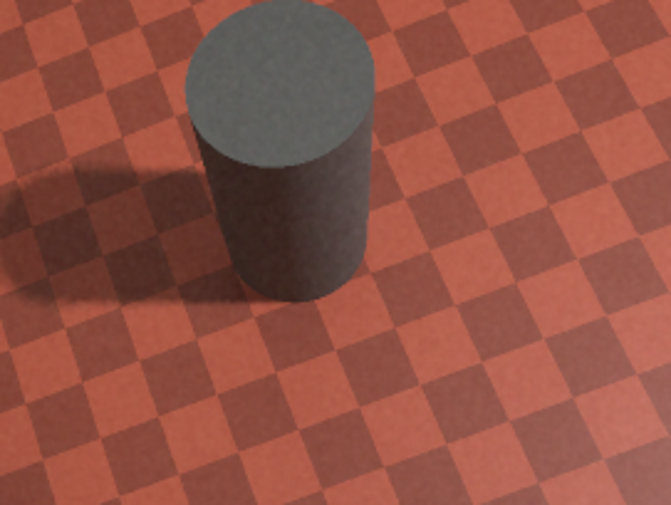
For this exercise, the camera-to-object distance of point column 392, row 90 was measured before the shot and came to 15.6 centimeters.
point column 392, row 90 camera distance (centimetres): 15.6
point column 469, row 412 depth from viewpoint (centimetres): 13.7
